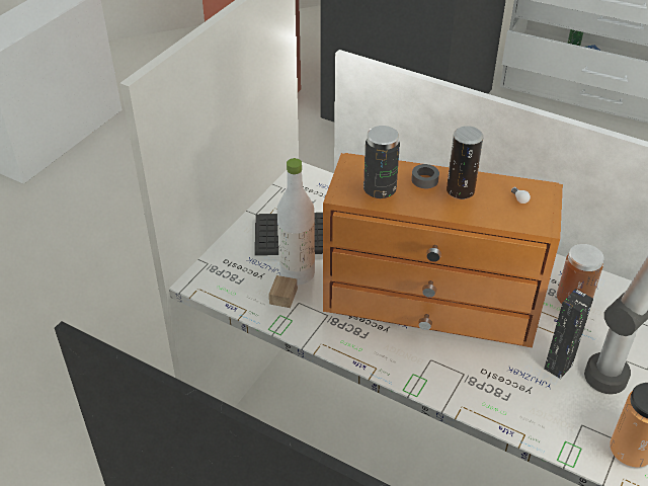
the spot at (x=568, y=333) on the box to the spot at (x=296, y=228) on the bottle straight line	56 cm
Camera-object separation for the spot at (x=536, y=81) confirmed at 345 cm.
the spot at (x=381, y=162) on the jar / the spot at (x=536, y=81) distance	213 cm
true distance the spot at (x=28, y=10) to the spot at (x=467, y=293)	207 cm
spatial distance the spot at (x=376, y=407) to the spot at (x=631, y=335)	97 cm
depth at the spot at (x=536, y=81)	345 cm
